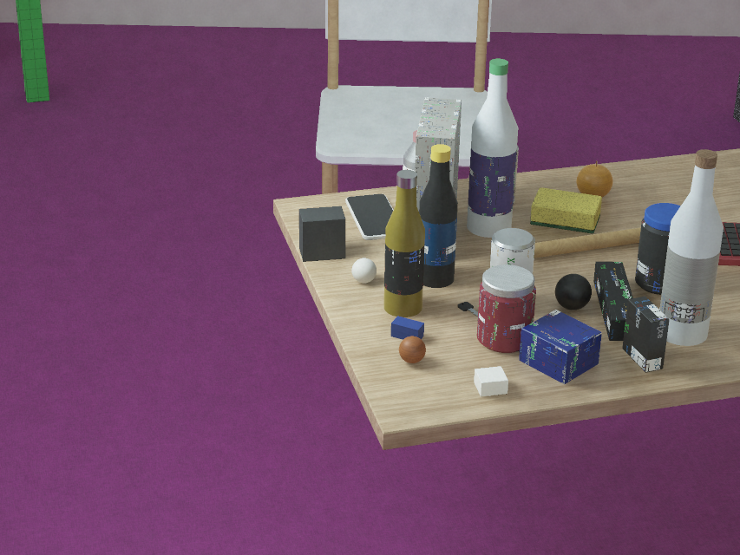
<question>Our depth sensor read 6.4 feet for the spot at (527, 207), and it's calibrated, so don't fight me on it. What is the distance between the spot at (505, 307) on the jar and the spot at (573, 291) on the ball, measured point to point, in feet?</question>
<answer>0.4 feet</answer>
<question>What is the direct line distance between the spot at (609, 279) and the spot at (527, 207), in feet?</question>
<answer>0.8 feet</answer>
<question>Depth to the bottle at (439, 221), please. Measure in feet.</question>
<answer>5.7 feet</answer>
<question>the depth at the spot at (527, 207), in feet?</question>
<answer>6.4 feet</answer>
